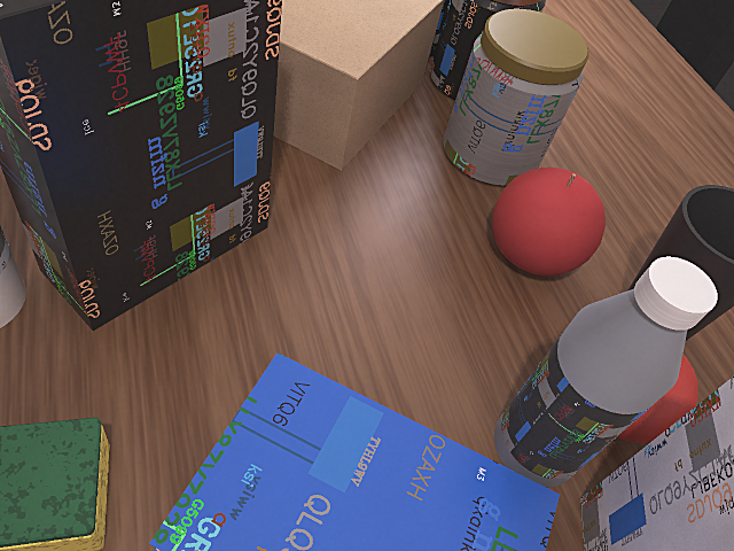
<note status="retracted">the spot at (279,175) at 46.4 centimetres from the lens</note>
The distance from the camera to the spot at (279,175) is 51.2 centimetres.
